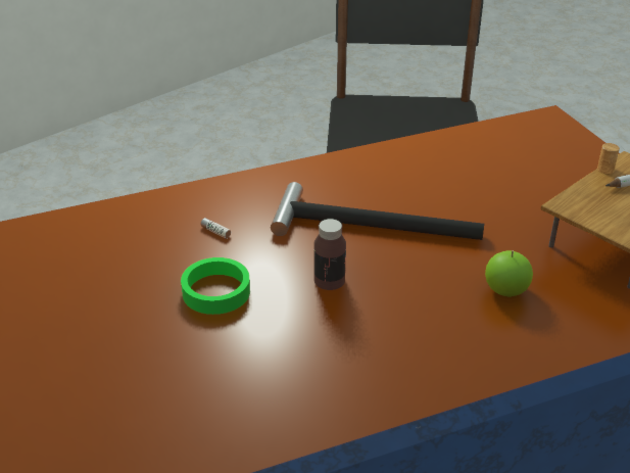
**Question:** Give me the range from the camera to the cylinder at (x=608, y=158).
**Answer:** That's 51 inches.

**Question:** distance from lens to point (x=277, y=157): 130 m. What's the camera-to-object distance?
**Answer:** I think there's been a mix-up: it looks like 130 inches, not 130 m.

